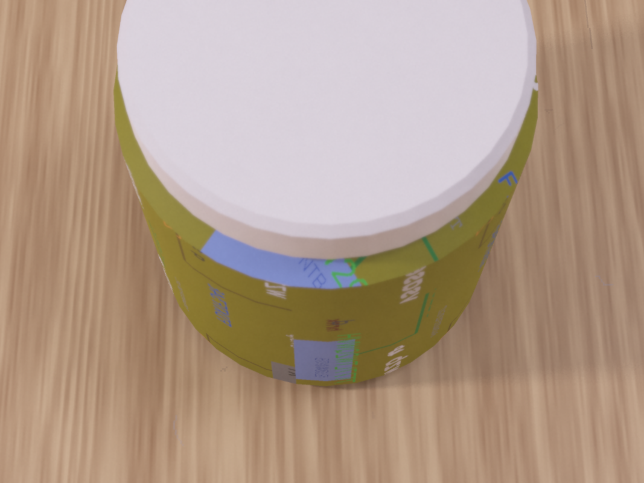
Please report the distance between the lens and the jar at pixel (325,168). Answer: 21.7 centimetres.
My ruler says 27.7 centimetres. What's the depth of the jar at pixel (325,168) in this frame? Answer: 27.7 centimetres.
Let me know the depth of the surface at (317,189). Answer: 27.5 centimetres.
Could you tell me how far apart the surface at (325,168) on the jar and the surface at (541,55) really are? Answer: 19.1 centimetres.
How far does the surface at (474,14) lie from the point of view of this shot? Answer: 29.2 centimetres.
